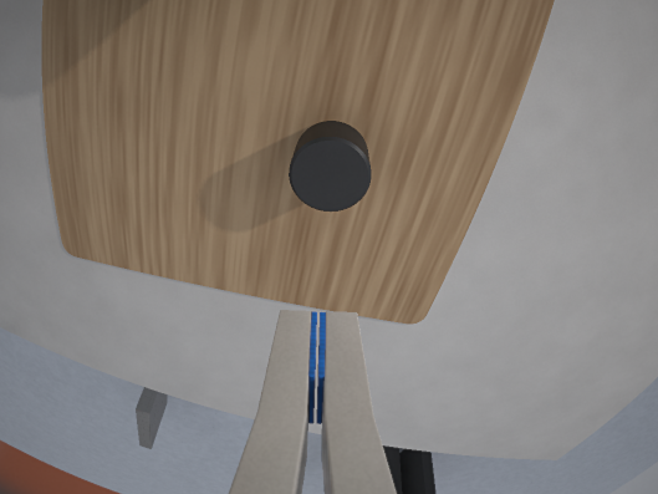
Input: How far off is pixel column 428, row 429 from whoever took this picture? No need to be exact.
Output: ~36 cm
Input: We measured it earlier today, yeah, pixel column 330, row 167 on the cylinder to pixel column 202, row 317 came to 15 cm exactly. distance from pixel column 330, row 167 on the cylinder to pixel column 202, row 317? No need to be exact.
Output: 15 cm
